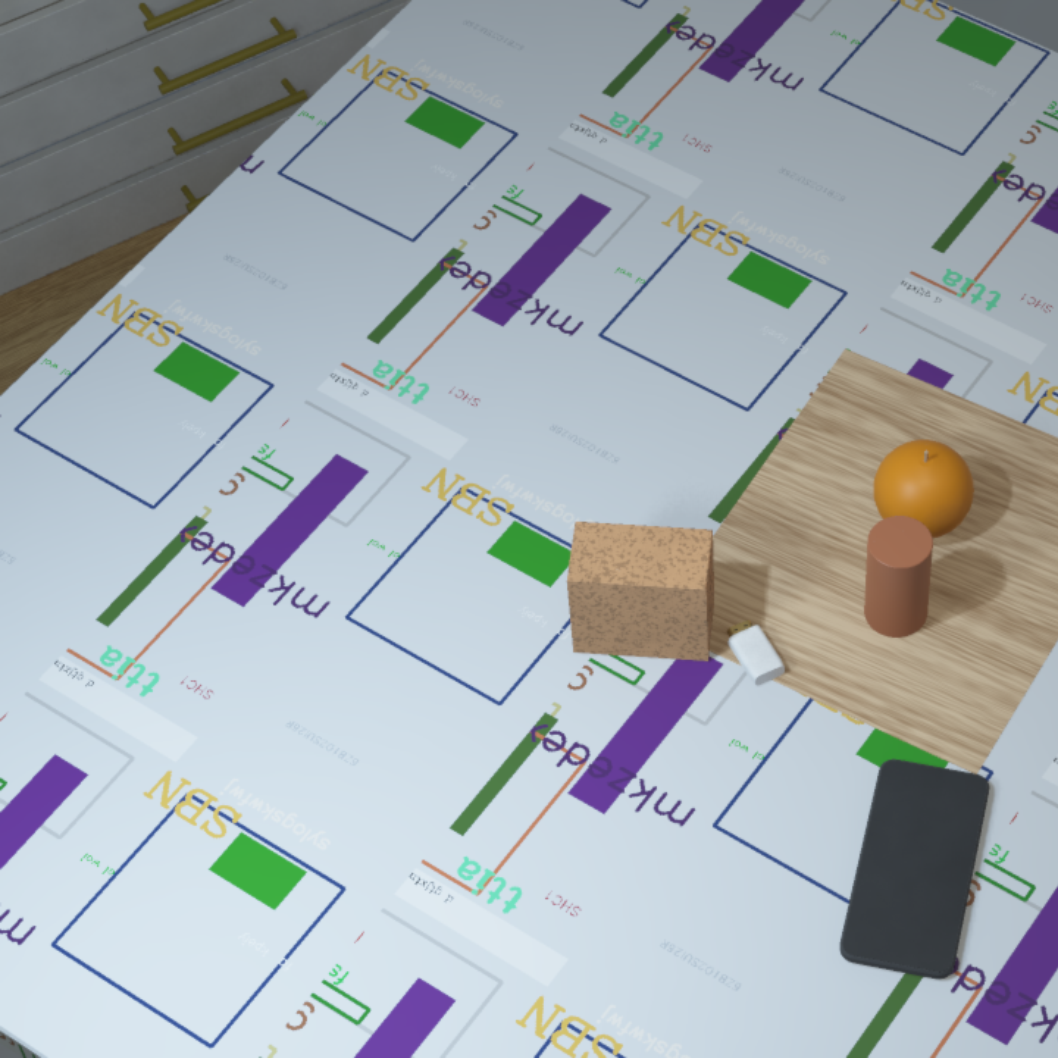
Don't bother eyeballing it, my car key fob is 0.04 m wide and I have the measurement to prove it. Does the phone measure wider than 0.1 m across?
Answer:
Nope.
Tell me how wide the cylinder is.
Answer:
0.04 m.
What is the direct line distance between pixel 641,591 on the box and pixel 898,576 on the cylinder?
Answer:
0.18 m.
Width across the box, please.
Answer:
0.1 m.
